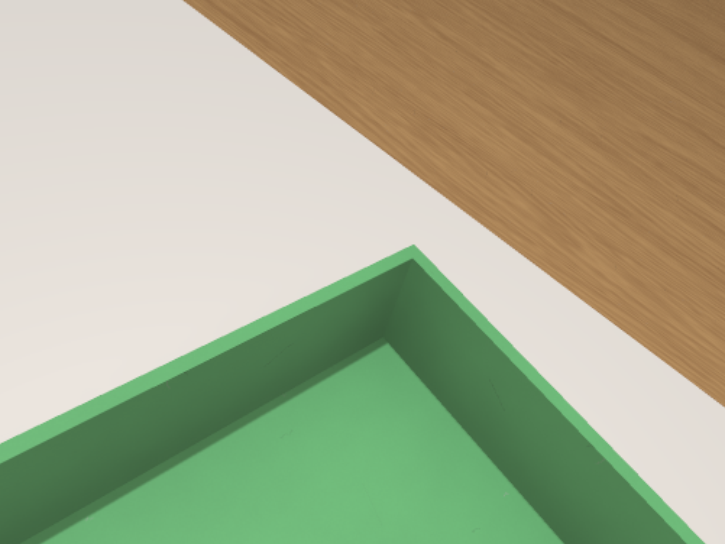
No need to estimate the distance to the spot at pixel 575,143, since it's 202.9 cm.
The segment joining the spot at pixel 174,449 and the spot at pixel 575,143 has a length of 197.1 cm.
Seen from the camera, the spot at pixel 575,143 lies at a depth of 202.9 cm.
